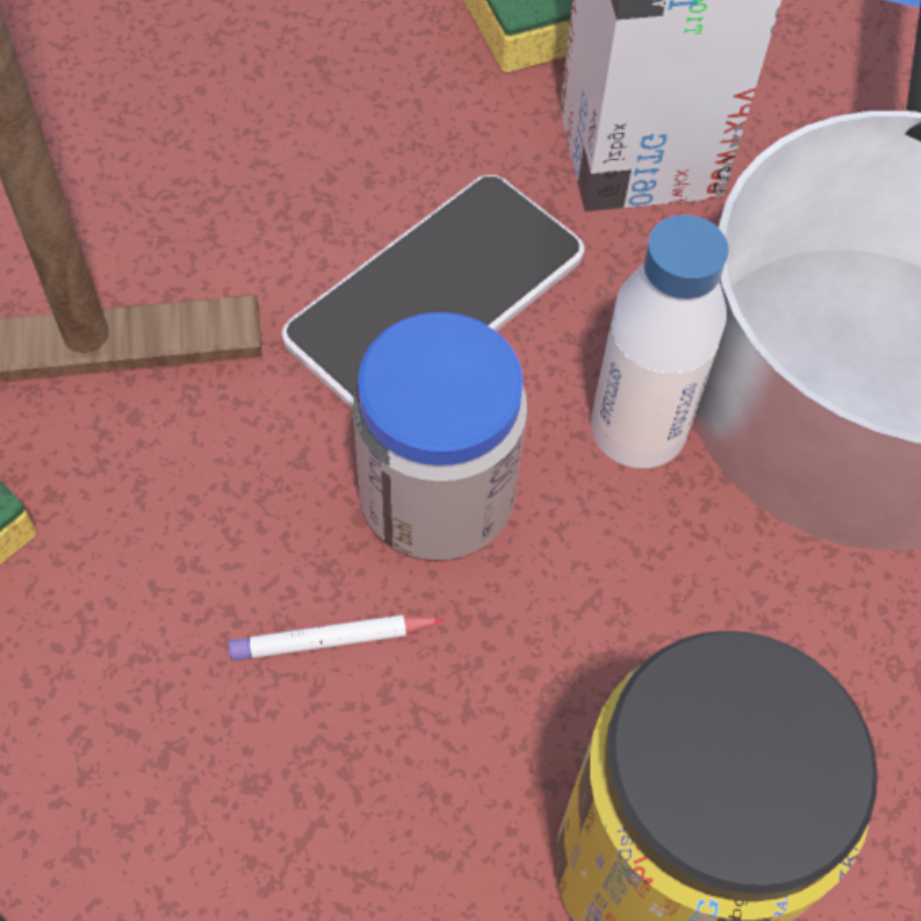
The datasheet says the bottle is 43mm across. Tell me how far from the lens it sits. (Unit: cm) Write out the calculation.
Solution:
Real span ~ 4.3 cm, as given
Opposite edges: (610, 323), (712, 358)
Span in the image = sqrt((712 - 610)**2 + (358 - 323)**2) = 108 px
Focal length ~ 1380 px
Distance = focal length * real span / span in the image = 1380 * 4.3 / 108 = 54.9 cm
